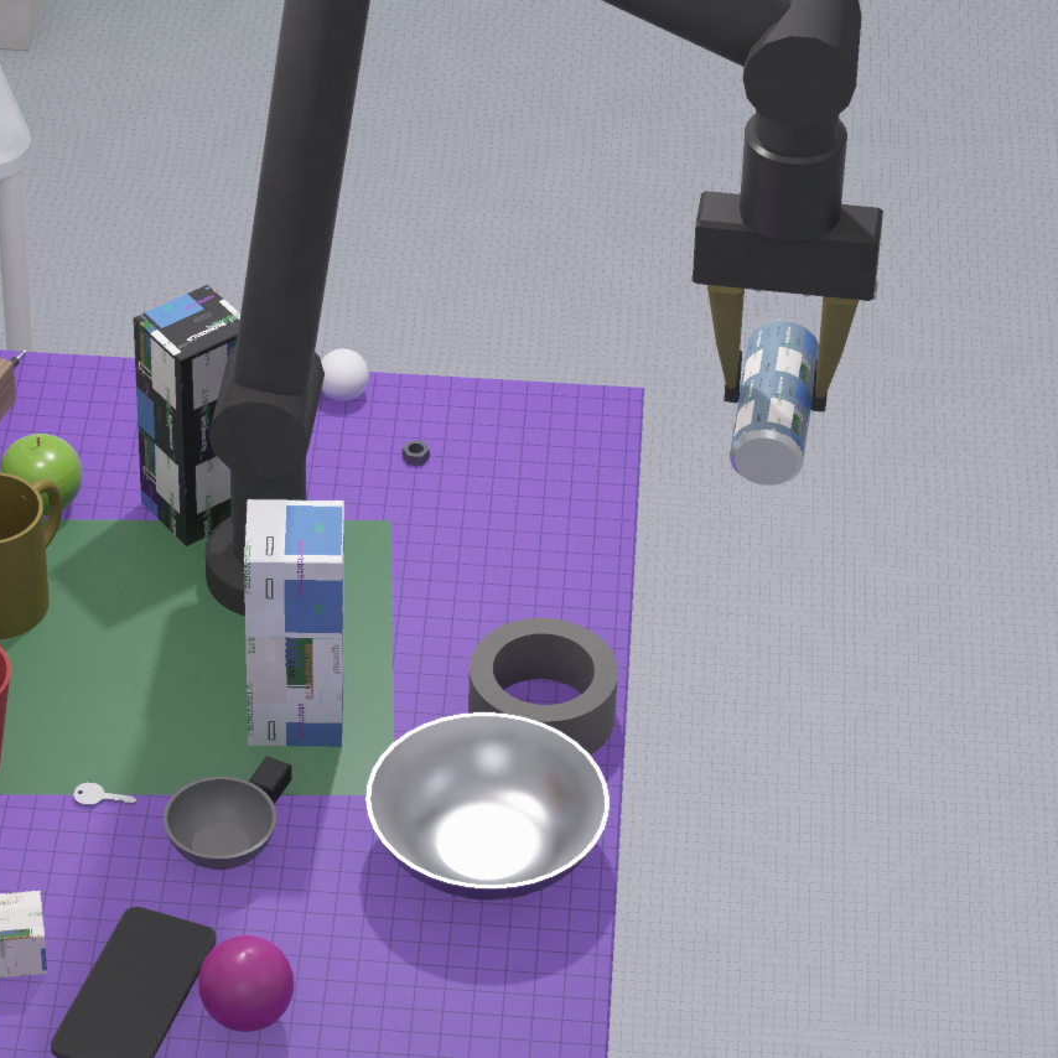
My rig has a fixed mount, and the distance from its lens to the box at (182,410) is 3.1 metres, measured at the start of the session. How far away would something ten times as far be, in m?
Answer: 31
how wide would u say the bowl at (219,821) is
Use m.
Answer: 0.08
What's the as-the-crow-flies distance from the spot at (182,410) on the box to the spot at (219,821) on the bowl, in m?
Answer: 0.33
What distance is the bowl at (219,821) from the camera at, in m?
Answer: 2.97
